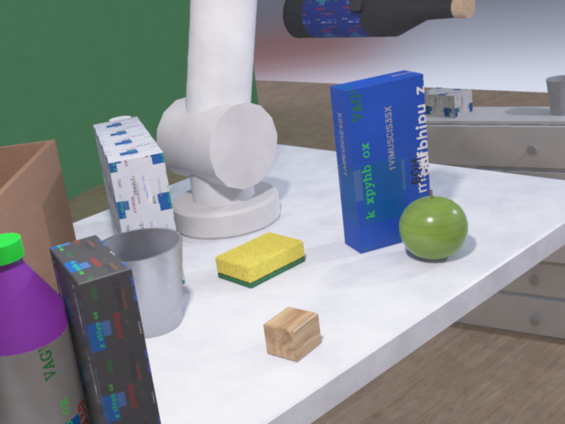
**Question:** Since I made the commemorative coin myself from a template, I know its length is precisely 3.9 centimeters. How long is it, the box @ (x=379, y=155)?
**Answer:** 19.2 centimeters

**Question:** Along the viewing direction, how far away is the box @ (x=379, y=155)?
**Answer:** 86.8 centimeters

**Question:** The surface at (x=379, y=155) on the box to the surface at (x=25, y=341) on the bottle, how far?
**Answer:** 47.5 centimeters

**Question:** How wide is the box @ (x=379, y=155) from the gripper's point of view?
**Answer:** 10 centimeters

